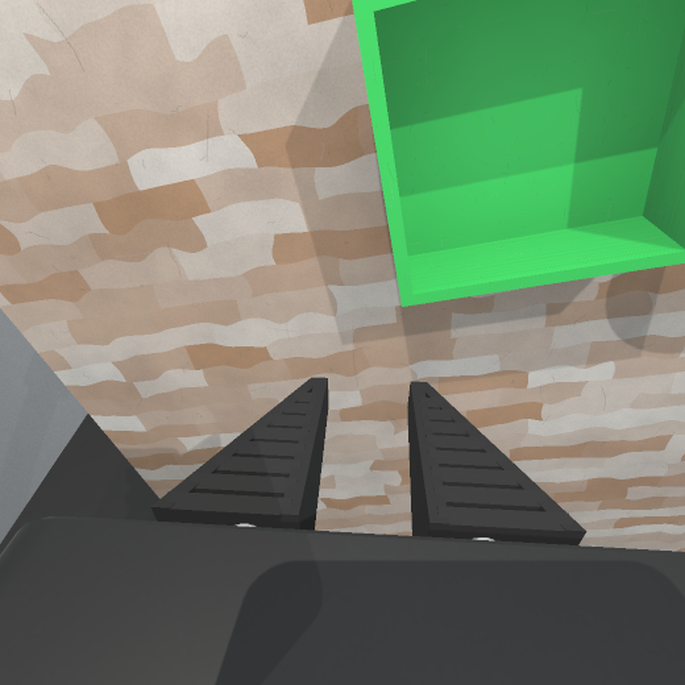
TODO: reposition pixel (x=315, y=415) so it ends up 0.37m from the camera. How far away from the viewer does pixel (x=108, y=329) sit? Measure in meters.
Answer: Around 0.236m.
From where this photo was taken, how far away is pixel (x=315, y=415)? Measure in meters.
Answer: It's 0.092m away.
